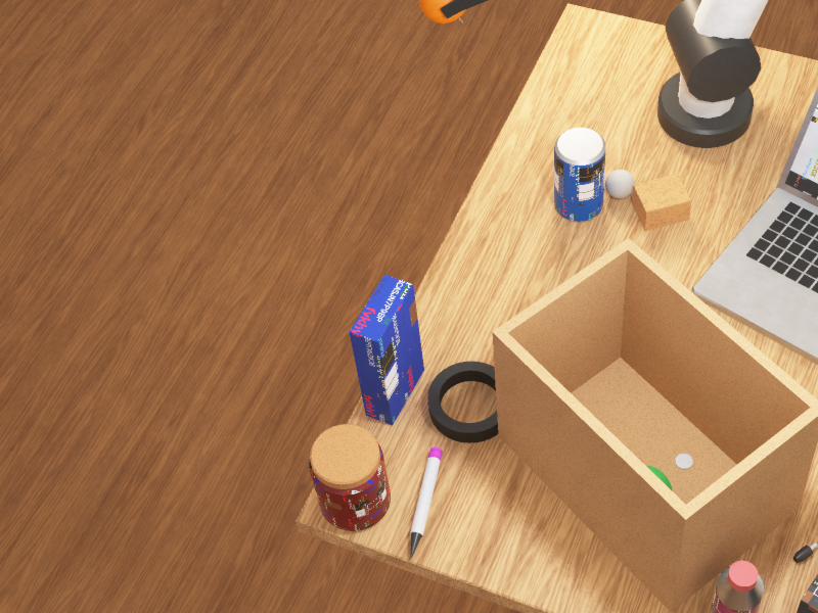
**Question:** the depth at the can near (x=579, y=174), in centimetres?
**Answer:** 185 cm

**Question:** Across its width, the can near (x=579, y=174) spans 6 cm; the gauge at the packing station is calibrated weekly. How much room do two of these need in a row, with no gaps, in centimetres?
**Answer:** 12 cm

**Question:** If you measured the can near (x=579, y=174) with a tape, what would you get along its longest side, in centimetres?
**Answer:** 12 cm

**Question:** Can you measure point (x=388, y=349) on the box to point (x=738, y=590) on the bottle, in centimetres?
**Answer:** 45 cm

